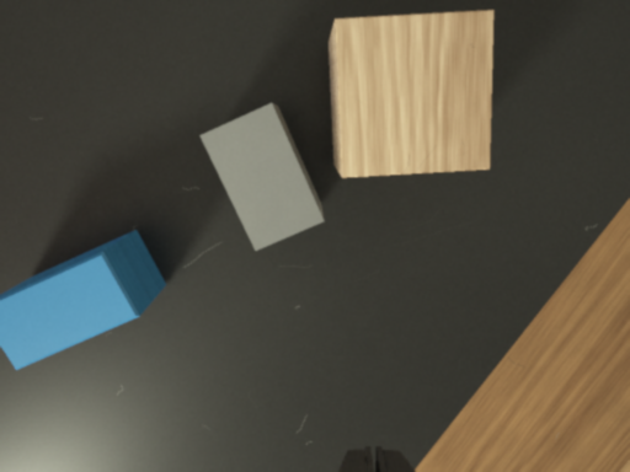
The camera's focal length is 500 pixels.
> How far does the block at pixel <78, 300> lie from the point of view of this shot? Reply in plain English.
I'd estimate 195 millimetres.
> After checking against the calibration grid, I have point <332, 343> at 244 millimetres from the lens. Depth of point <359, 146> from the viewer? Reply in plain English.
171 millimetres.
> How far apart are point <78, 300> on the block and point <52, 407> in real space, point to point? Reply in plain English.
91 millimetres
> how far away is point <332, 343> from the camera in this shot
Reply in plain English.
Depth: 244 millimetres.
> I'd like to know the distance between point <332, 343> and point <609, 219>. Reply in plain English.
It comes to 143 millimetres.
